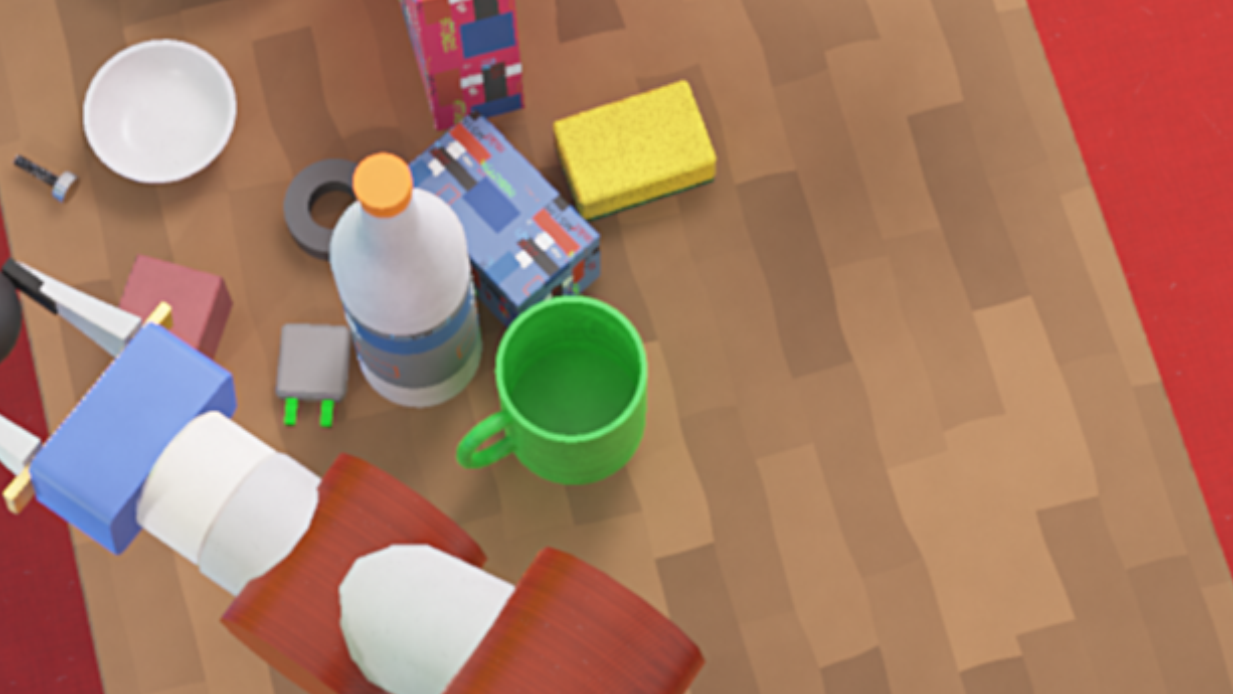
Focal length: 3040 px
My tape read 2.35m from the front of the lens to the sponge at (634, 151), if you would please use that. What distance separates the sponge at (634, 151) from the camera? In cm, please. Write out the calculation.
Distance from the camera = 235.0 cm (your figure)
So the depth is 235.0 cm.
